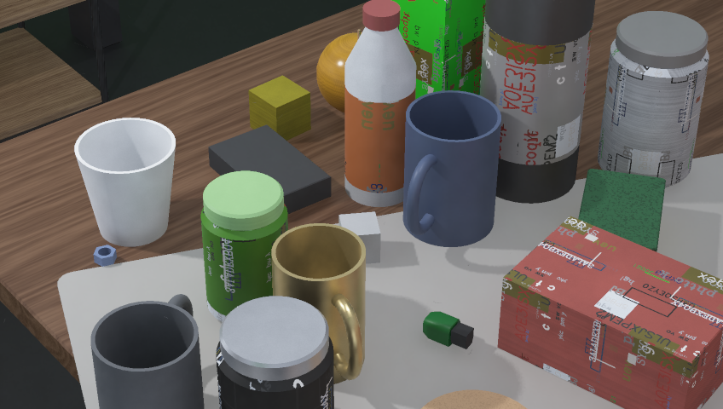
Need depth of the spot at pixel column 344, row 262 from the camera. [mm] Looks like 1096 mm.
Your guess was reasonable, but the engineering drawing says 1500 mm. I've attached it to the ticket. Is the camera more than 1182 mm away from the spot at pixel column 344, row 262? yes
